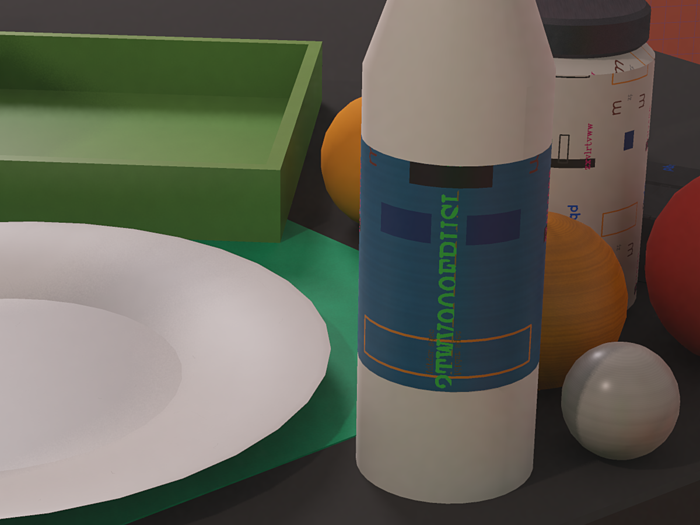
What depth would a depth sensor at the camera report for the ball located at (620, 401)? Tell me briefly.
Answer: The ball located at (620, 401) has a depth from the camera of 58.4 cm.
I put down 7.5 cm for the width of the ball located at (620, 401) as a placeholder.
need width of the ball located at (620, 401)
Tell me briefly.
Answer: The true width of the ball located at (620, 401) is 3.9 cm.
